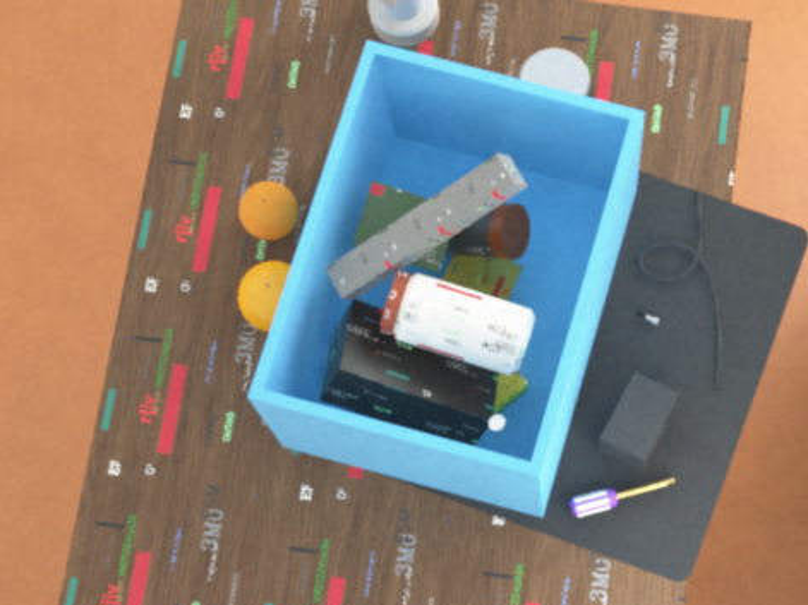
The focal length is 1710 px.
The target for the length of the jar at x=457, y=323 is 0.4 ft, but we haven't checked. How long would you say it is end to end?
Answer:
Approximately 0.5 ft.
